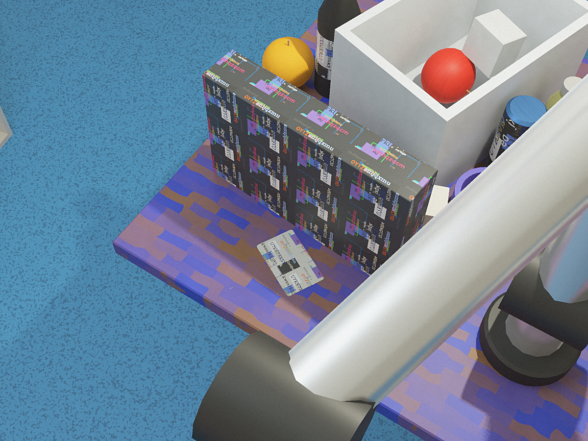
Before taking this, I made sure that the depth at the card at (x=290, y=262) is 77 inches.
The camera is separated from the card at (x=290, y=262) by 77 inches.
